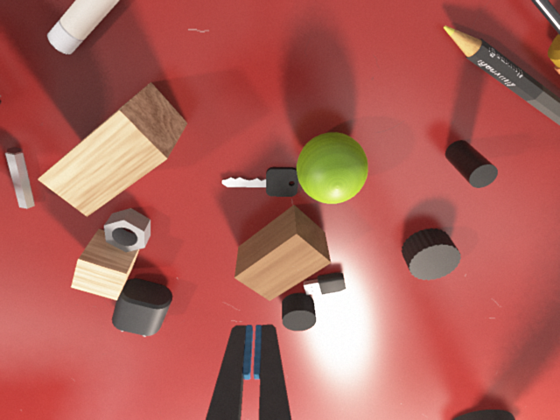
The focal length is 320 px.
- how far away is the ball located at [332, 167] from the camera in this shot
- ~16.3 cm
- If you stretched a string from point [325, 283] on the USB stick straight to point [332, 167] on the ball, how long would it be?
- ~12.6 cm
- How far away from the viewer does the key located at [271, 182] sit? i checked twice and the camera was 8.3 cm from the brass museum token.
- ~20.7 cm
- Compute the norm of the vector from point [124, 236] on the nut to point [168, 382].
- ~22.5 cm
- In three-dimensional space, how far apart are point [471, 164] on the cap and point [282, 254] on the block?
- ~12 cm
